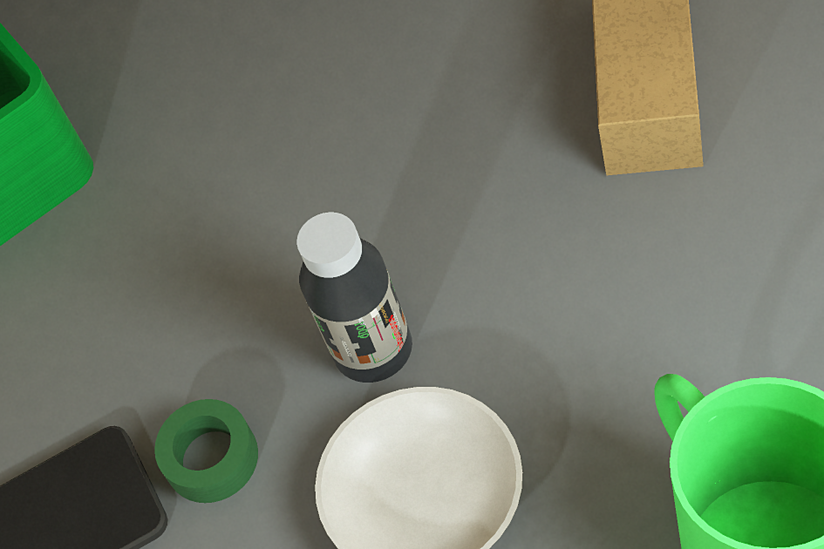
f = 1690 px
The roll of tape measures 2 inches across.
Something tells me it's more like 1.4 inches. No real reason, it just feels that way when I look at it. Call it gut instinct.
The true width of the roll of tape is 2 inches.
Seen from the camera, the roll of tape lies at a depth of 35.5 inches.
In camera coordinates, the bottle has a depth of 33 inches.
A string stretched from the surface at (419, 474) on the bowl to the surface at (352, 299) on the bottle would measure 3.9 inches.
